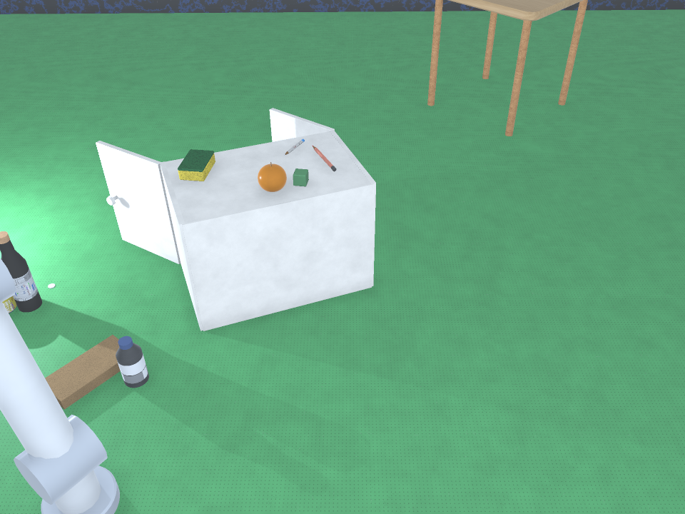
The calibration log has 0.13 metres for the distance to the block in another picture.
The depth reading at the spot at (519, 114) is 2.58 metres.
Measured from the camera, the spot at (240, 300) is 1.62 metres away.
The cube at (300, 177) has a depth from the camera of 1.53 metres.
